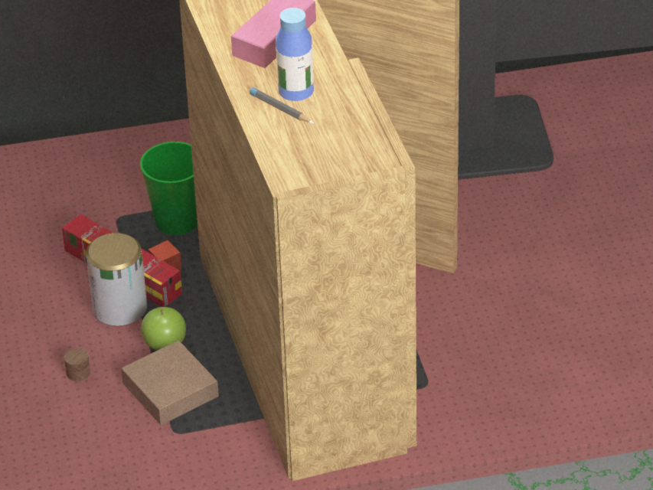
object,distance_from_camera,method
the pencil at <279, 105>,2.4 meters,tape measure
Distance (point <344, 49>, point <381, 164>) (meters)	0.3
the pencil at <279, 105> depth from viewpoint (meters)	2.4
